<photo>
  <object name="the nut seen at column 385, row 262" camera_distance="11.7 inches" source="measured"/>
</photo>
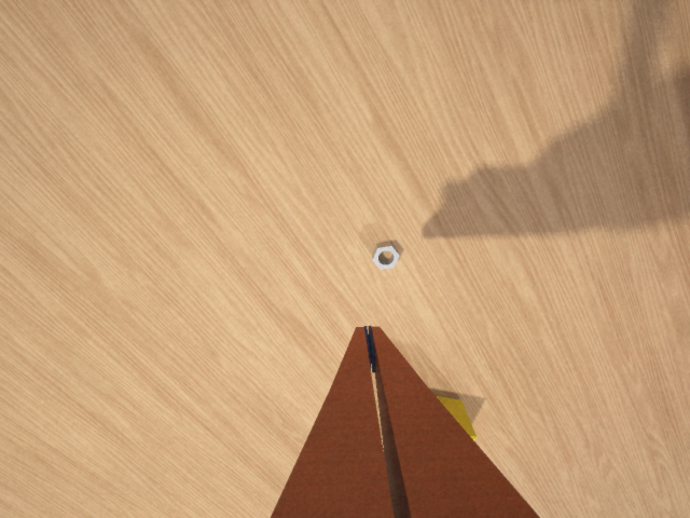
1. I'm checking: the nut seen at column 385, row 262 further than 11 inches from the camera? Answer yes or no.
yes
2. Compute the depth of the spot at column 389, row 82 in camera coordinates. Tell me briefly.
9.7 inches from the camera.
